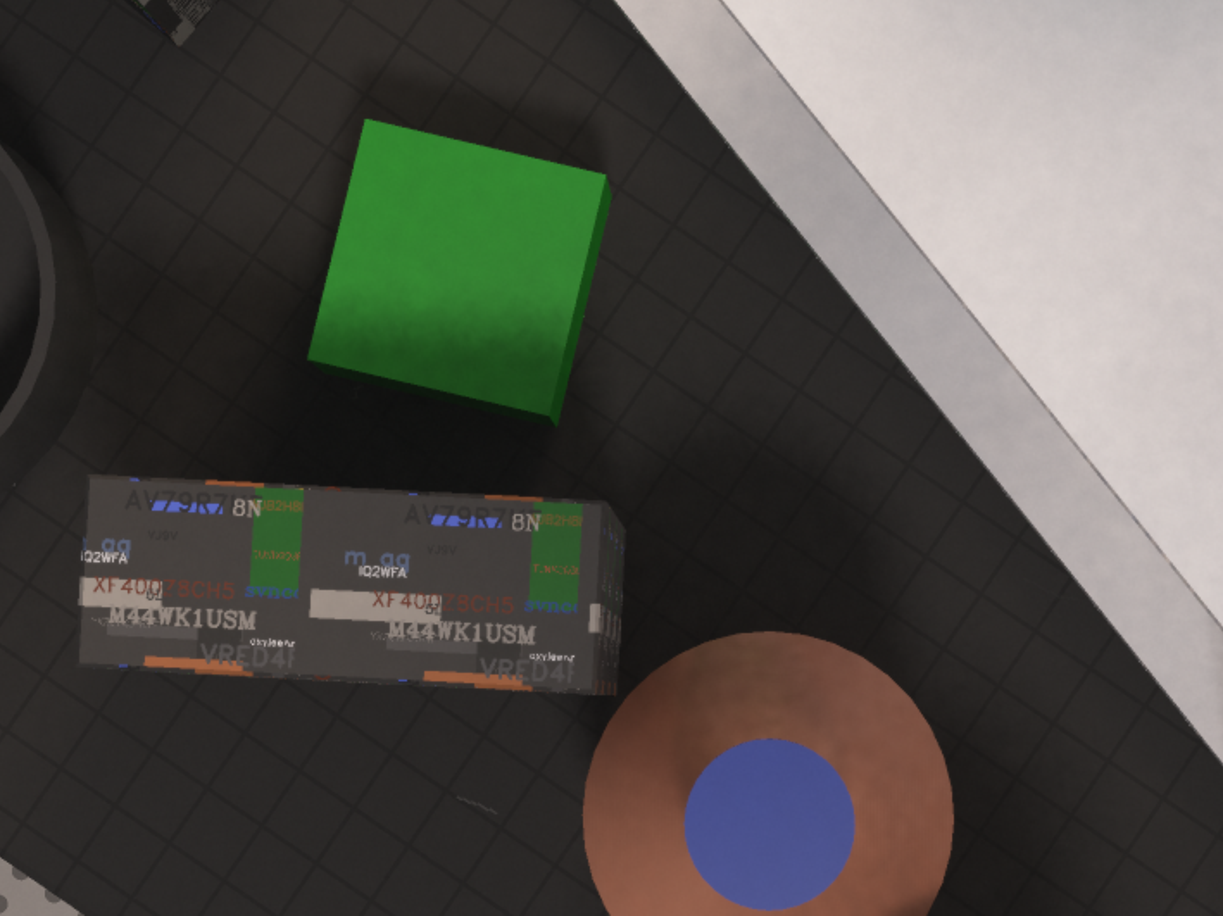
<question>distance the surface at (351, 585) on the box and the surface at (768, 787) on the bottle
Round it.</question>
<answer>approx. 10 cm</answer>
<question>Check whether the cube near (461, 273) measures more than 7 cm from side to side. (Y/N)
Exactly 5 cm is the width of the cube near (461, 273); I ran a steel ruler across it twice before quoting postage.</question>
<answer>N</answer>
